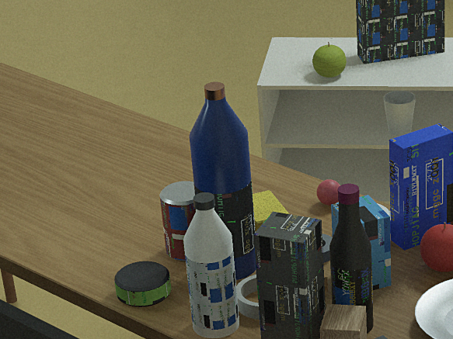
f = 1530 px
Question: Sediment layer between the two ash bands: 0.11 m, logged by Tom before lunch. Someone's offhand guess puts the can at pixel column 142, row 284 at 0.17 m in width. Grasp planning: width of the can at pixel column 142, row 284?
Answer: 0.08 m

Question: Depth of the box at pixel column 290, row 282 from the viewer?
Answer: 2.14 m

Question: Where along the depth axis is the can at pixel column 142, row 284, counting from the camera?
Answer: 2.32 m

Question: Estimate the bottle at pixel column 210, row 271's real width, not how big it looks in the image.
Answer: 0.07 m

